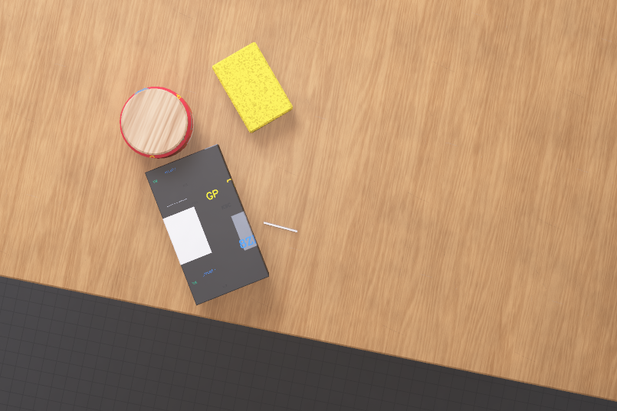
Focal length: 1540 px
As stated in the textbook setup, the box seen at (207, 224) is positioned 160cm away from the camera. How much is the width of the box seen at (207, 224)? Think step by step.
Depth = 160.0 cm (given)
Opposite edges: (170, 239), (243, 210)
Size in pixels = √((243 - 170)² + (239 - 210)²) = 79 px
Actual size = depth · size in pixels / focal length = 160.0 · 79 / 1540 = 8.2 cm
